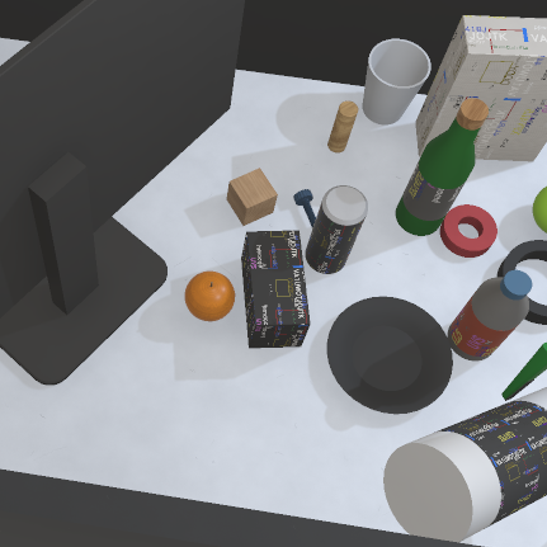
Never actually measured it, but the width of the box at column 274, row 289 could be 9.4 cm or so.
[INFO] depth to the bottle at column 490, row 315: 102.5 cm
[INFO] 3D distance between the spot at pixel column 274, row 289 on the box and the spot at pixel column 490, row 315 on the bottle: 23.9 cm
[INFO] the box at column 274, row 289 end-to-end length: 13.7 cm
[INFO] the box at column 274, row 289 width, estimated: 7.1 cm
